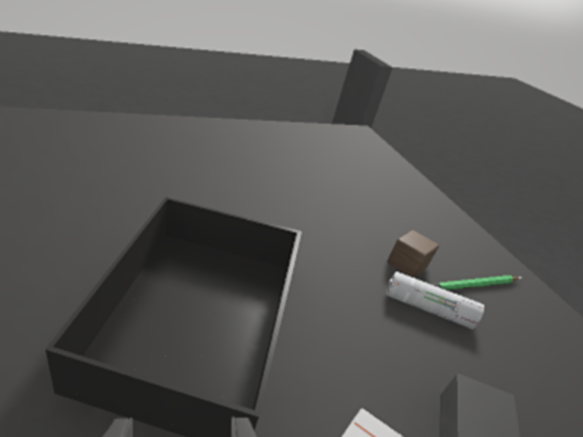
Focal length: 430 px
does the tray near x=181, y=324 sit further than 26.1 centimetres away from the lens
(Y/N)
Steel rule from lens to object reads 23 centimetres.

N

